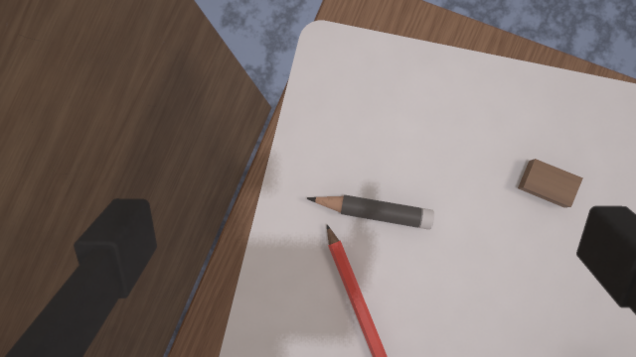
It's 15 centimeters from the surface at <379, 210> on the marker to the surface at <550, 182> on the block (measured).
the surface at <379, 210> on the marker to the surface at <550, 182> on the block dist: 15 centimeters
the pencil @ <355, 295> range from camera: 40 centimeters
